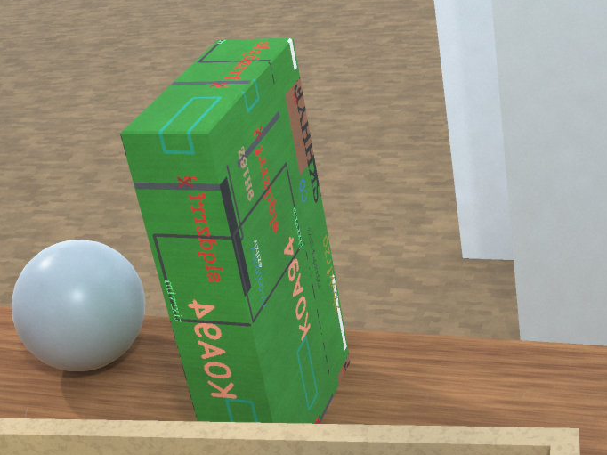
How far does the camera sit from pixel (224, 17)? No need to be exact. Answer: ~380 centimeters
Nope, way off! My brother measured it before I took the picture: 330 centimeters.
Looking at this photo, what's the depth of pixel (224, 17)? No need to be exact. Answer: 330 centimeters
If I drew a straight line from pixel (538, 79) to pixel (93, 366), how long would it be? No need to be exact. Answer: ~102 centimeters
